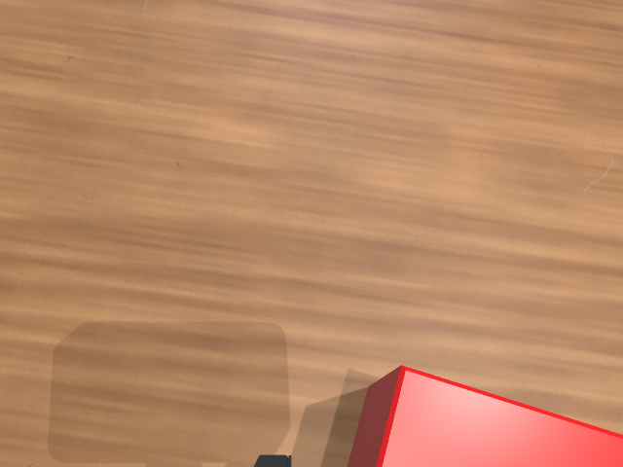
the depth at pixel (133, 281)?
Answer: 8.7 inches
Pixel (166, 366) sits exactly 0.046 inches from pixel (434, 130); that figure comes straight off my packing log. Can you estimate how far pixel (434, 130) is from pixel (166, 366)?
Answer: Roughly 5.7 inches. The 0.046 inches figure must have the wrong number or unit.
